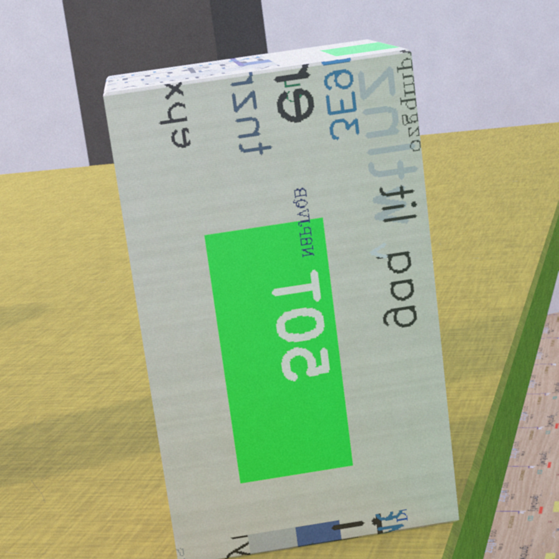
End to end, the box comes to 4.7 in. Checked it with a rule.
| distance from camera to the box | 11.9 in |
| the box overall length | 4.7 in |
